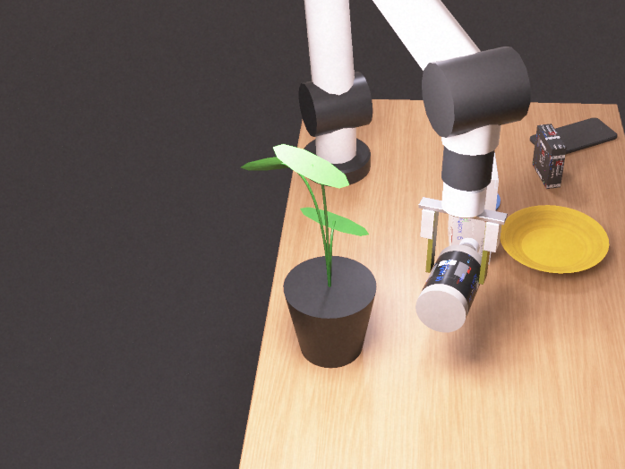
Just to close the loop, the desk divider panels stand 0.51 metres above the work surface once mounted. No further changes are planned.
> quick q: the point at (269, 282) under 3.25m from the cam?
yes
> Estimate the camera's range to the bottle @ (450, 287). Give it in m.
1.37m
